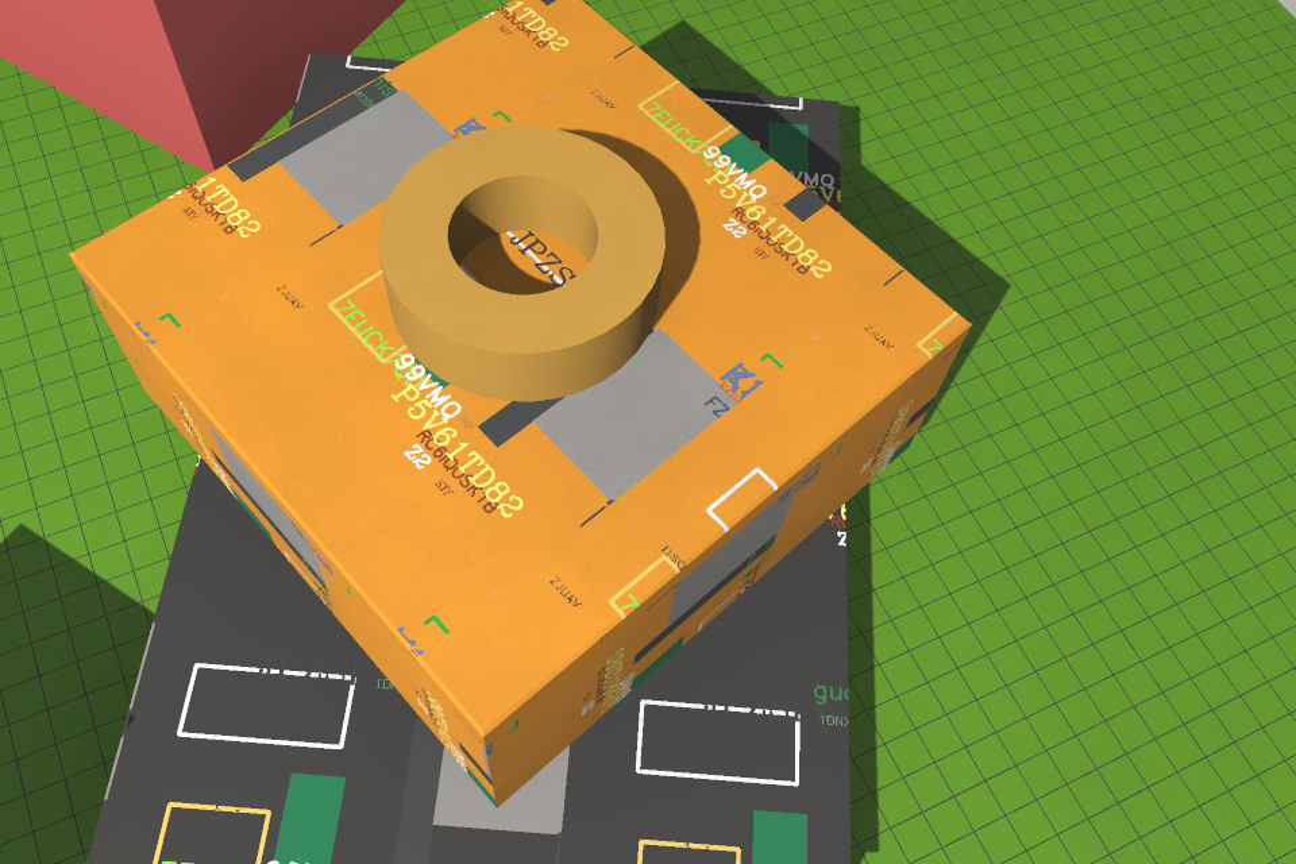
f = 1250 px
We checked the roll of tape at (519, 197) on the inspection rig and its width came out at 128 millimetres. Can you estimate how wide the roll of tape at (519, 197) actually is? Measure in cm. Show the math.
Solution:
True span = 12.8 cm (as stated)
So the width is 12.8 cm.
